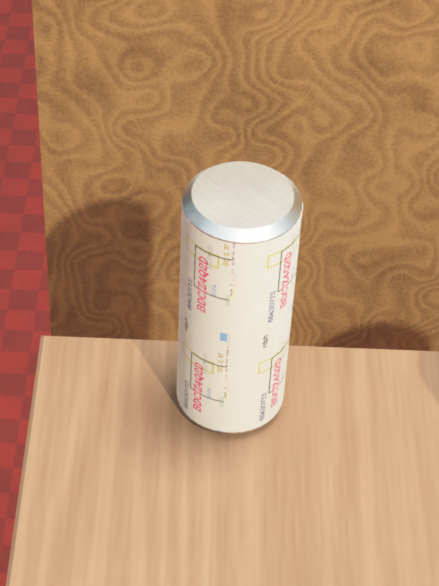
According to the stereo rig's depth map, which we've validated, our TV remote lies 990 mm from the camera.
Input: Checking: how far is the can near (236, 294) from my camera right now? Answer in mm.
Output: roughly 668 mm
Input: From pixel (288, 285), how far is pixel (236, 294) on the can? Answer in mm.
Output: roughly 27 mm
